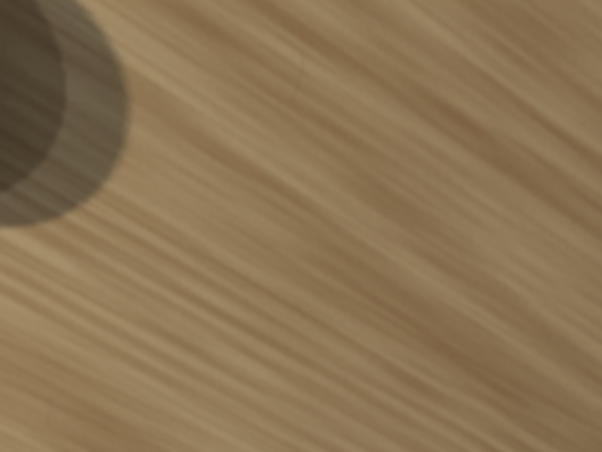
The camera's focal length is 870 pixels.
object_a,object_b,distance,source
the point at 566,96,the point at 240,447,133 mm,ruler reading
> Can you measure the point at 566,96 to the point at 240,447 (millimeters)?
133
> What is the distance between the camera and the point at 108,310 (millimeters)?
229
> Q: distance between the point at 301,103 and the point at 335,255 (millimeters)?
42
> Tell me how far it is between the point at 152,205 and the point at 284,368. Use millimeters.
59
